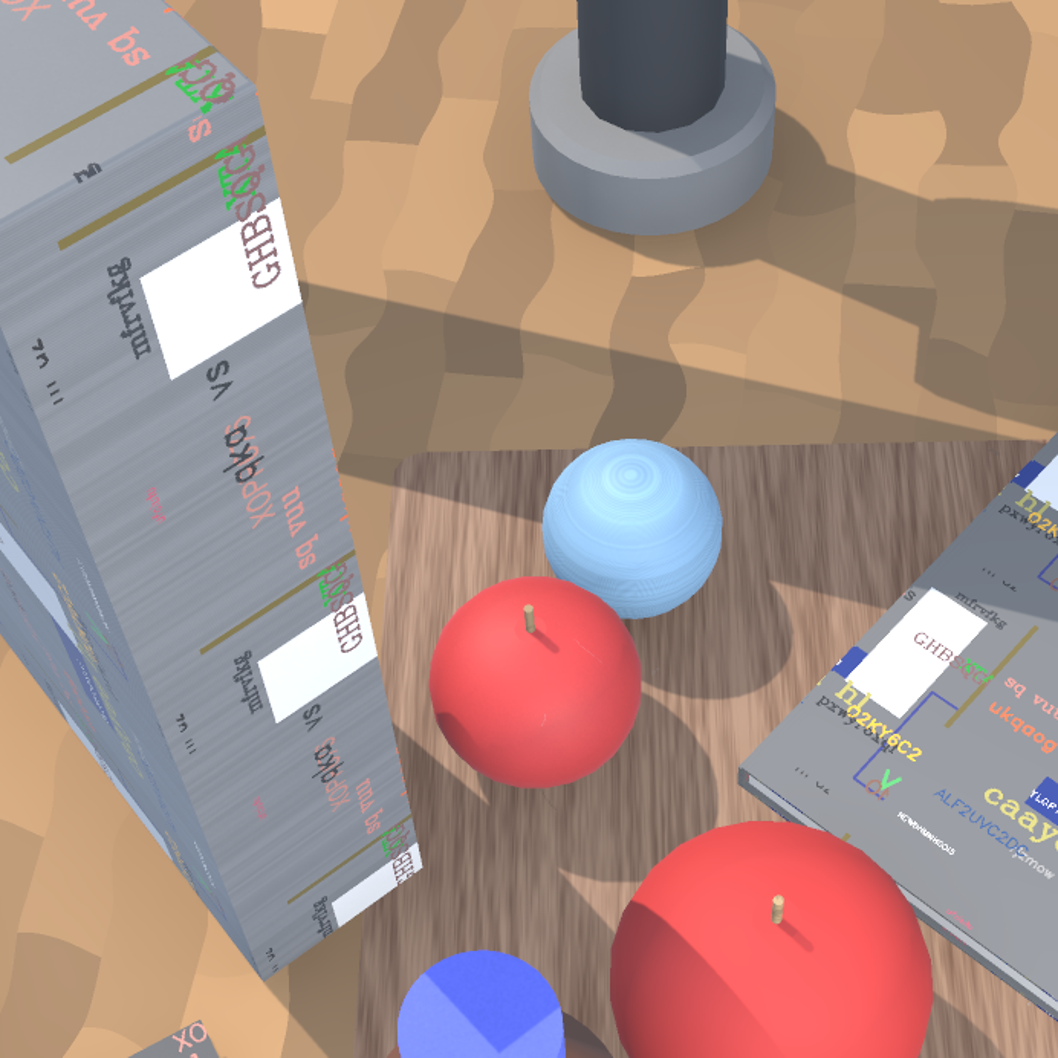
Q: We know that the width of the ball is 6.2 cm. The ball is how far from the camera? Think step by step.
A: True span = 6.2 cm (your figure)
Endpoints: (558, 479), (710, 571)
Apparent span = √((710 - 558)² + (571 - 479)²) = 178 px
Focal length ≈ 2010 px
Depth = focal length × true span / apparent span = 2010 × 6.2 / 178 = 70.0 cm
